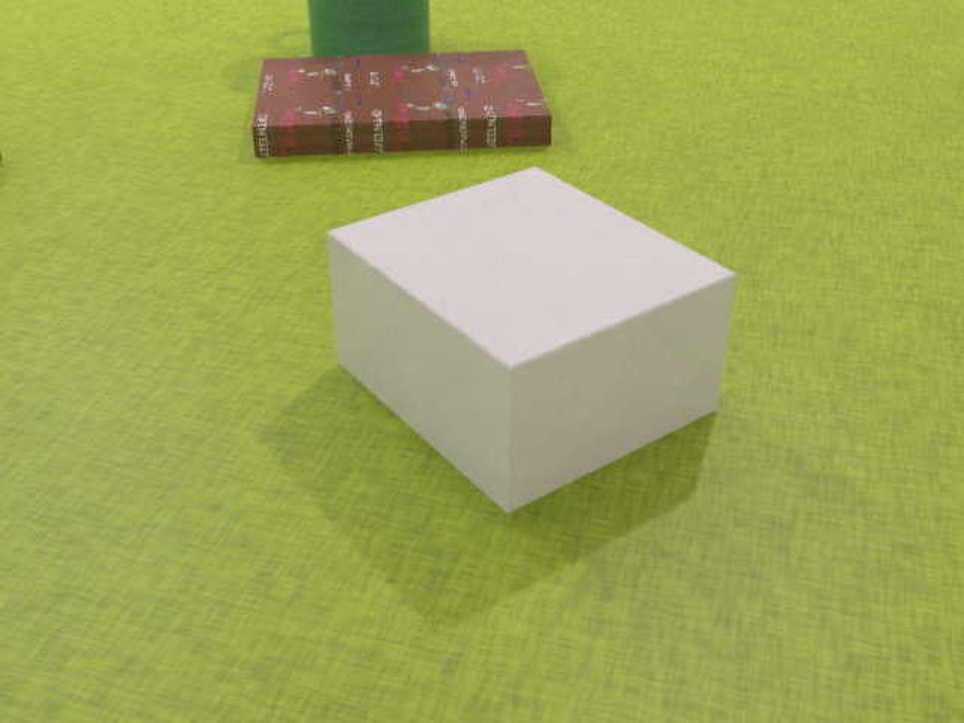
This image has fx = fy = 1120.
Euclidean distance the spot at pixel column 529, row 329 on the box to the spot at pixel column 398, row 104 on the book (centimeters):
35
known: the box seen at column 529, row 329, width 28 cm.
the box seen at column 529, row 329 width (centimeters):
28
